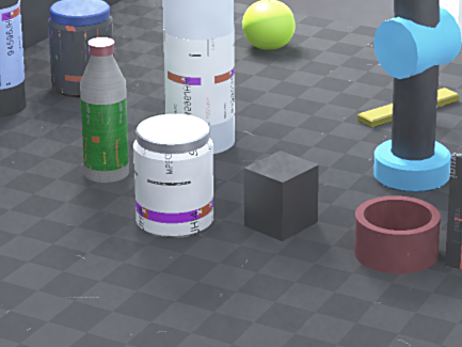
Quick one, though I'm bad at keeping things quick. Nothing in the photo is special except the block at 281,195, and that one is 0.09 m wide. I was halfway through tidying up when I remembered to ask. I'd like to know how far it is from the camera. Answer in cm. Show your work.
Physical span: about 9.0 cm (from the question)
Opposite edges: (244, 195), (317, 195)
Span in the image = 317 - 244 = 73 px
Focal length: about 1470 px
Depth = focal length * physical span / span in the image = 1470 * 9.0 / 73 = 181.2 cm
